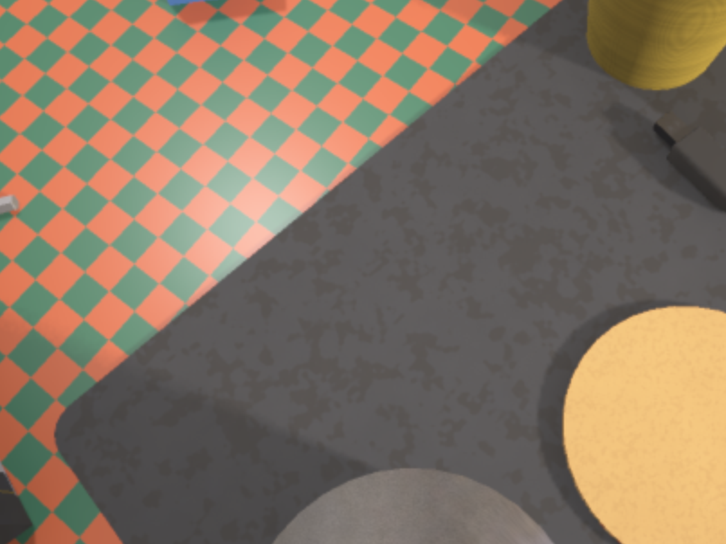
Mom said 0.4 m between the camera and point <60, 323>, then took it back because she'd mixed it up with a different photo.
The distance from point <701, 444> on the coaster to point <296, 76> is 0.21 m.
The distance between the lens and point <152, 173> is 0.3 m.
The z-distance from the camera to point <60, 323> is 0.28 m.
